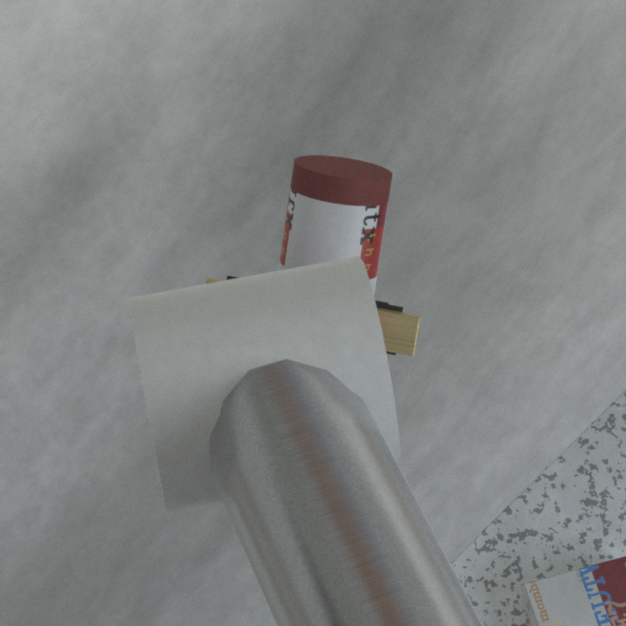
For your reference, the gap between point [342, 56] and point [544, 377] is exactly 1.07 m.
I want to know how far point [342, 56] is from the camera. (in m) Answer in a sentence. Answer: The distance from the camera to point [342, 56] is 2.47 m.
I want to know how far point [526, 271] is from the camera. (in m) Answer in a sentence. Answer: Point [526, 271] has a depth from the camera of 3.18 m.
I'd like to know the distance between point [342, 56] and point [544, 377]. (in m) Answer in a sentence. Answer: The direct distance between point [342, 56] and point [544, 377] works out to 1.07 m.
